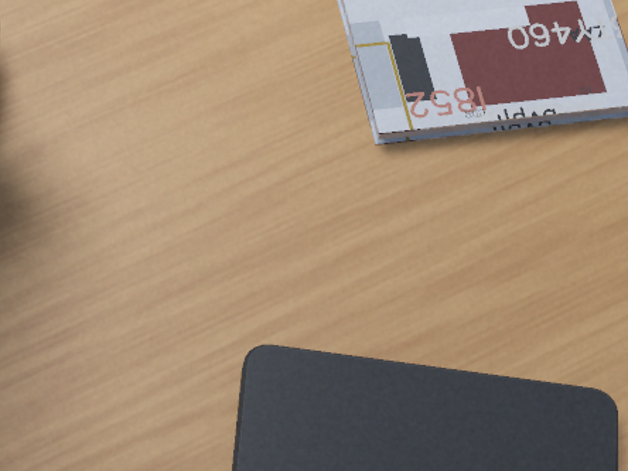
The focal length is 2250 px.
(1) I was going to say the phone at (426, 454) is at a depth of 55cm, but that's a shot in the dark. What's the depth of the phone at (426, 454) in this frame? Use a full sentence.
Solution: The depth of the phone at (426, 454) is 87.7cm.
